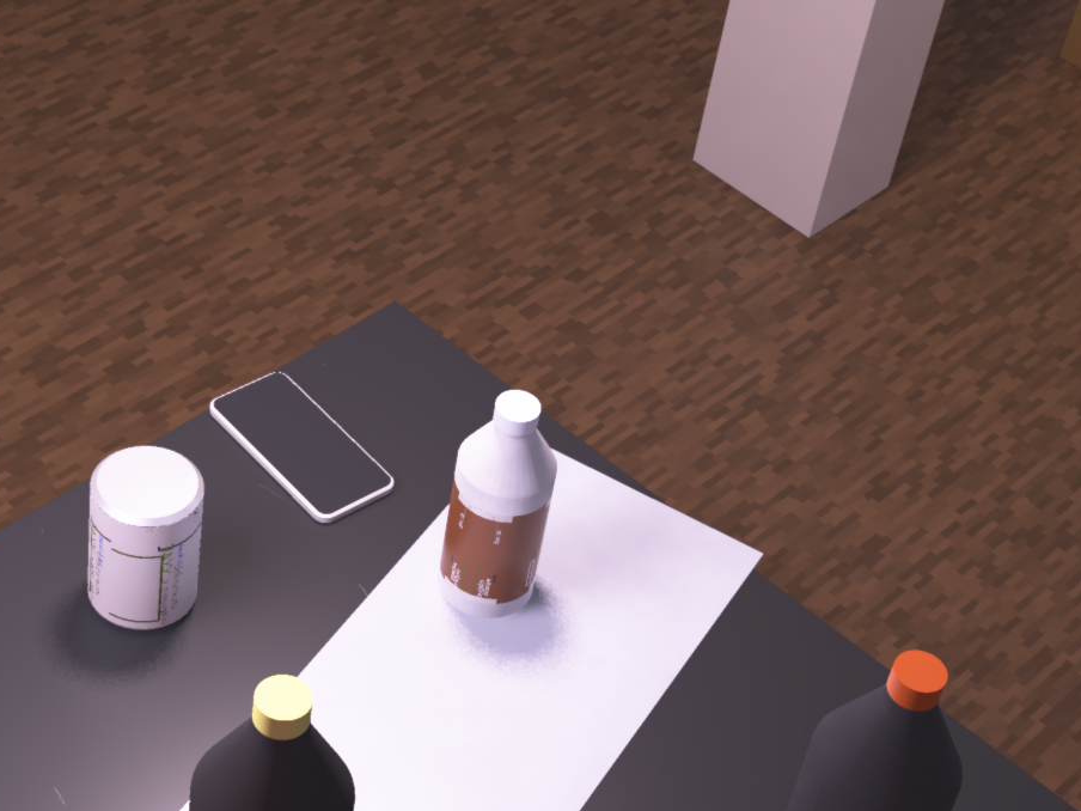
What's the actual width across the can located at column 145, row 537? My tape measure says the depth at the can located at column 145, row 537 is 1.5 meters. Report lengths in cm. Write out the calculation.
Distance from the camera = 150.0 cm (as stated)
Endpoints: (88, 536), (200, 539)
Size in pixels = √((200 - 88)² + (539 - 536)²) = 112 px
Focal length ≈ 2530 px
Real size = distance from the camera · size in pixels / focal length = 150.0 · 112 / 2530 = 6.6 cm
